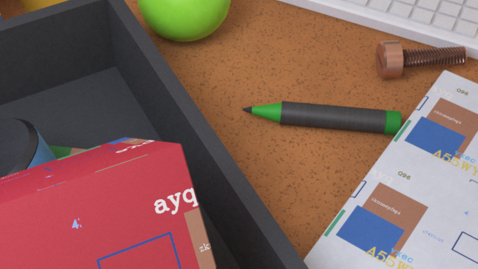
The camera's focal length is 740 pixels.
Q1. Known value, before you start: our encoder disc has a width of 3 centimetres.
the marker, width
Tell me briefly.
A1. Approximately 1.8 centimetres.

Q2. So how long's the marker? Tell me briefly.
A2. 12.1 centimetres end to end.

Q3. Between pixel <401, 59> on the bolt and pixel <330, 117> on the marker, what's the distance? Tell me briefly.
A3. ~8.2 centimetres

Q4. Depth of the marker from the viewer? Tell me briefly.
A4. It's 56.6 centimetres away.

